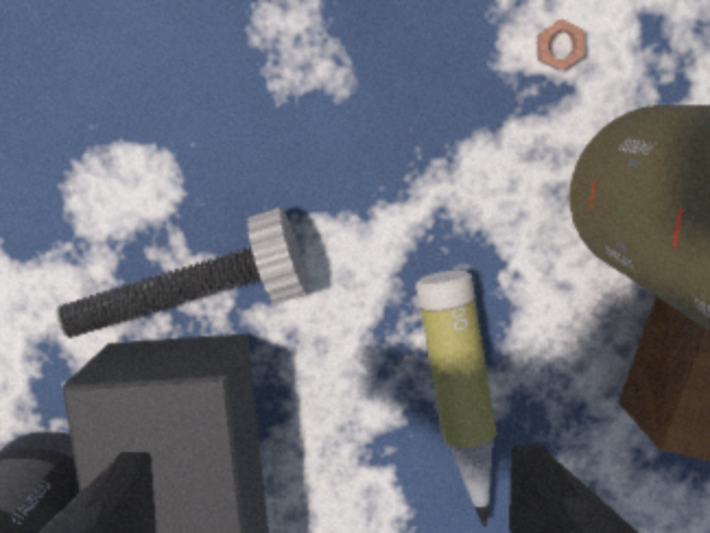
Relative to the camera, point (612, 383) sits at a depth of 11 inches.
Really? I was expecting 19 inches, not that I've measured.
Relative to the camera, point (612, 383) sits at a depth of 11 inches.
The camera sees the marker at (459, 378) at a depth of 10 inches.
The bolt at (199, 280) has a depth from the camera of 10 inches.
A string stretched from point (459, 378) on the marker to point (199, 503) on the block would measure 4 inches.
